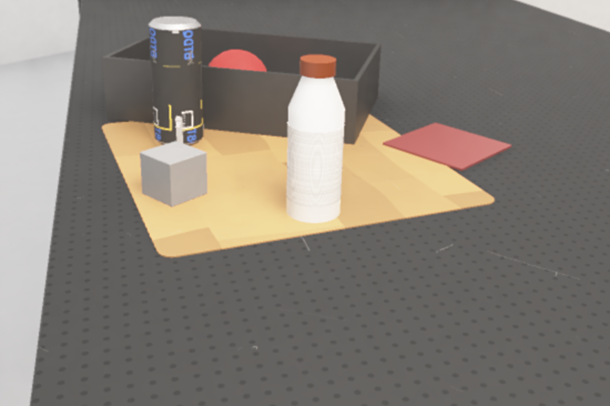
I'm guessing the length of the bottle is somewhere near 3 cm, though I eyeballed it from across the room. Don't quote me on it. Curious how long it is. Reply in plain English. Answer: The overall length of the bottle works out to 14.6 cm.
